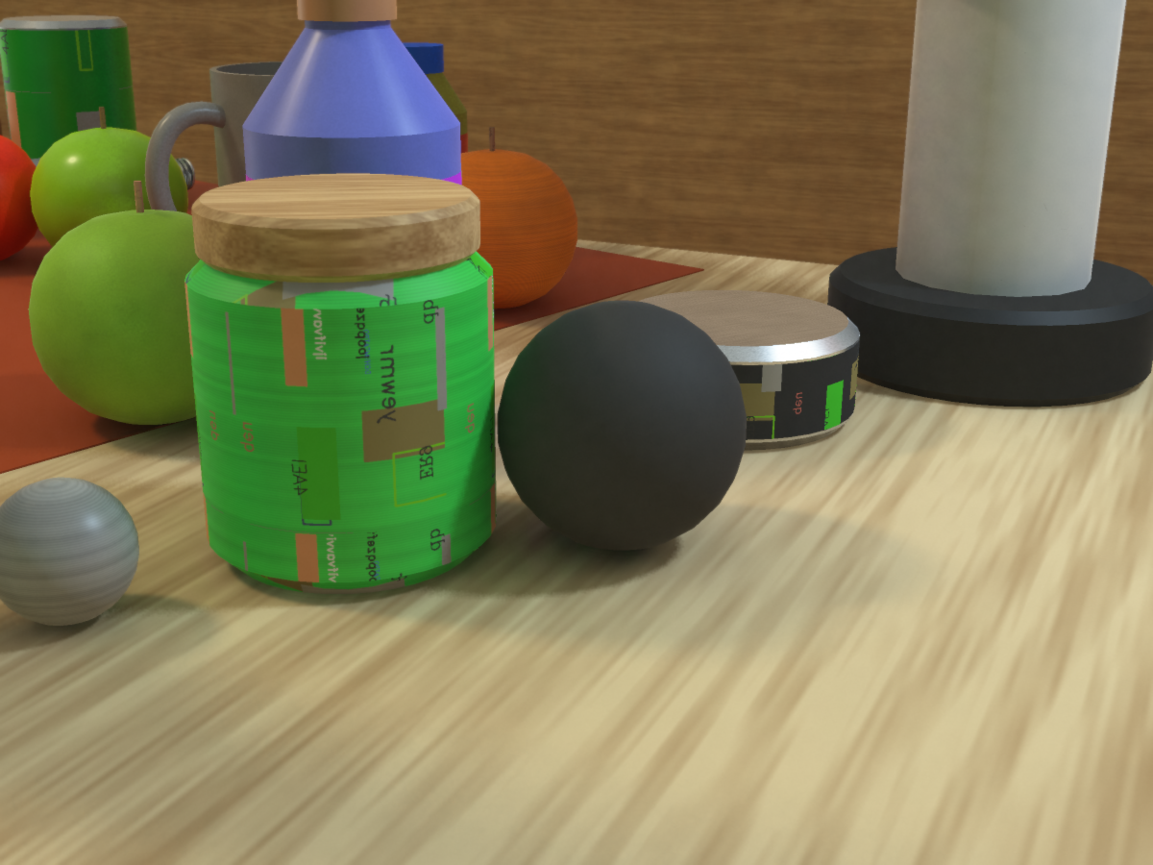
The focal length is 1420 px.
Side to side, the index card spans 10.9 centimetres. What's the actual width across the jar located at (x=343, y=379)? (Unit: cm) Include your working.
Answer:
Depth ≈ 35.9 cm
Edges: (194, 385), (494, 381)
Size in the image = √((494 − 194)² + (385 − 381)²) = 300 px
Physical size = depth × size in the image ÷ focal length = 35.9 × 300 ÷ 1420 = 7.6 cm
